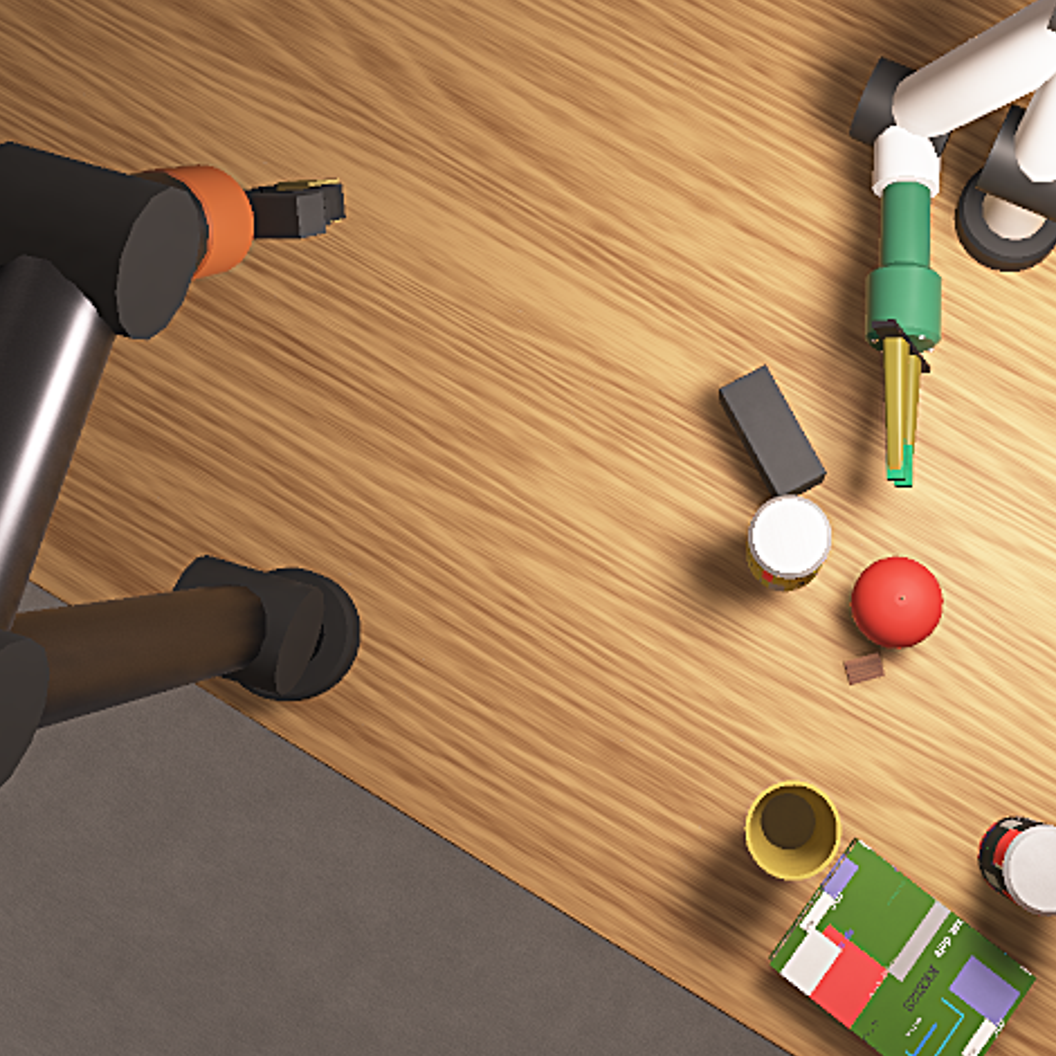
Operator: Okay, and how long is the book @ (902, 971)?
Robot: 180 mm.
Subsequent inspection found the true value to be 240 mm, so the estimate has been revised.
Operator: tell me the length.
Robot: 240 mm.
